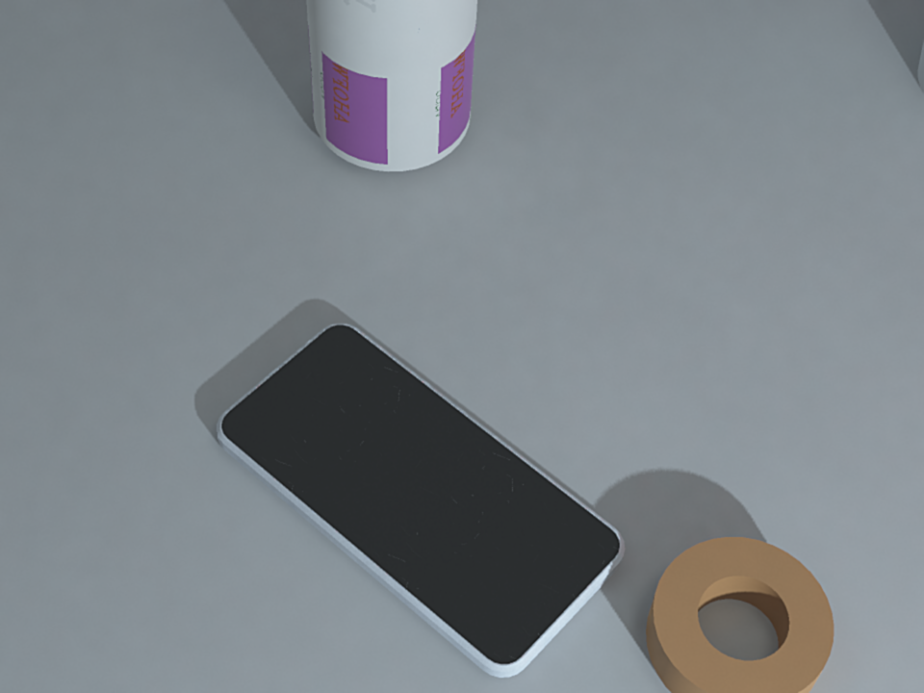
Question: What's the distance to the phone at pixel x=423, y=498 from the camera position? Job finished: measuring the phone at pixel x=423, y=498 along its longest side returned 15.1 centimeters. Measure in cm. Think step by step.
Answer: Real size ≈ 15.1 cm (from the question)
Endpoints: (277, 367), (571, 618)
Size in the image = sqrt((571 - 277)^2 + (618 - 367)^2) = 387 px
Focal length ≈ 1550 px
Distance = focal length * real size / size in the image = 1550 * 15.1 / 387 = 60.5 cm
